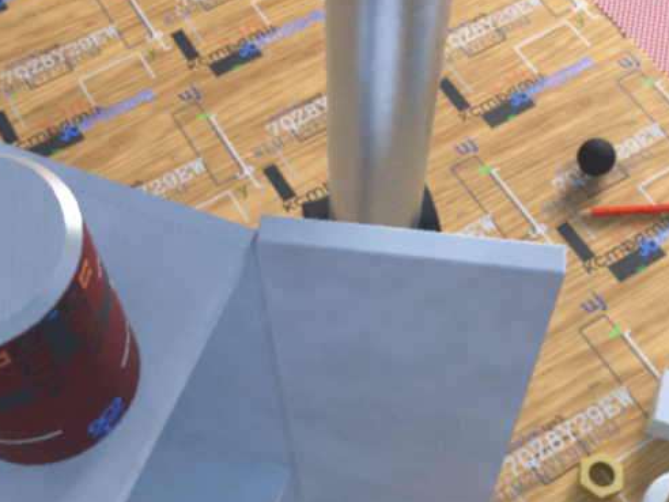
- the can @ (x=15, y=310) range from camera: 12.8 inches
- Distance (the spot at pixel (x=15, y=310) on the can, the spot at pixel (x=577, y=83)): 40.4 inches
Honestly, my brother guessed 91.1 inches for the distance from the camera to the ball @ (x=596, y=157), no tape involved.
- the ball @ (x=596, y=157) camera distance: 45.4 inches
